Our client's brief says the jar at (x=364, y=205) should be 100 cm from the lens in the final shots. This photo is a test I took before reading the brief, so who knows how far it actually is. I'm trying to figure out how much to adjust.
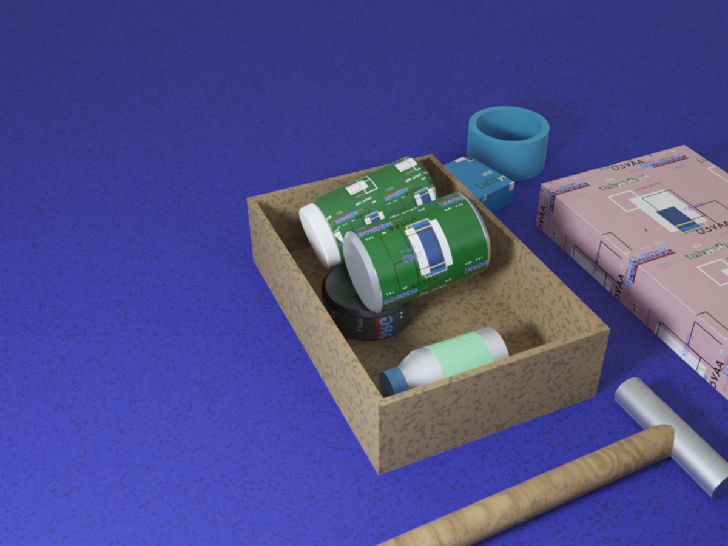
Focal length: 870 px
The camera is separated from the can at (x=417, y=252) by 71.3 cm.
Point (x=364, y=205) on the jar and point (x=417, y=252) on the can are 10.2 cm apart.
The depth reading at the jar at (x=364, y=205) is 79.4 cm.
